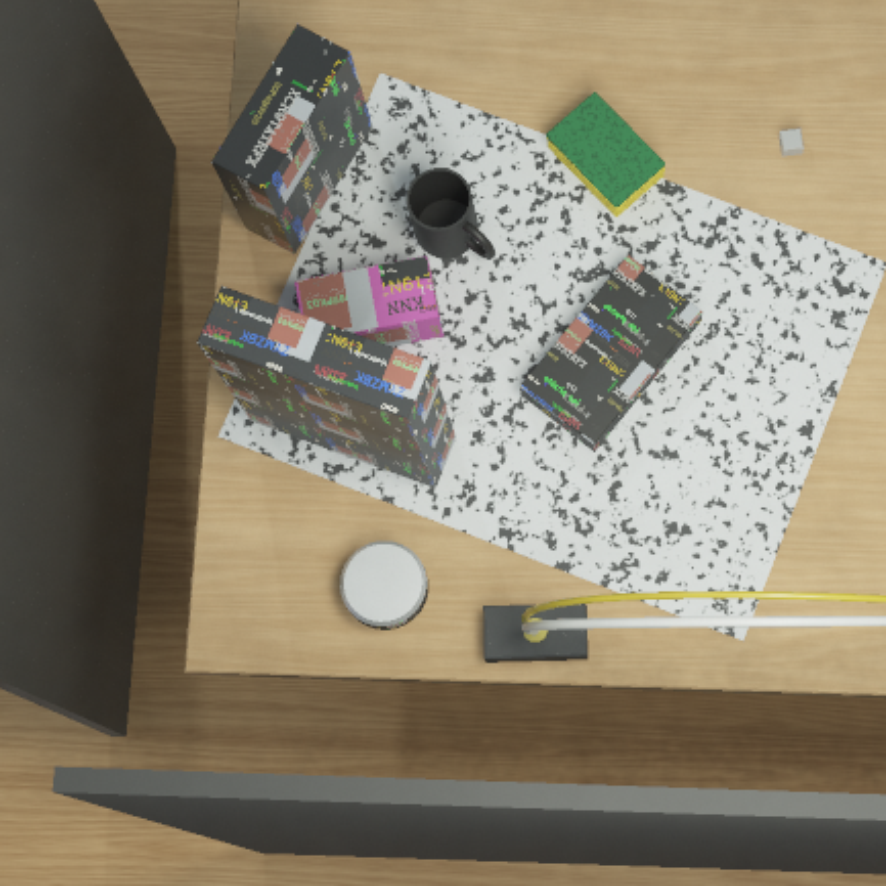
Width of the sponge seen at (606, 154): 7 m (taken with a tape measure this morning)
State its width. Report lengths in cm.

That 7 m doesn't fit this picture. I'd estimate 7 cm.

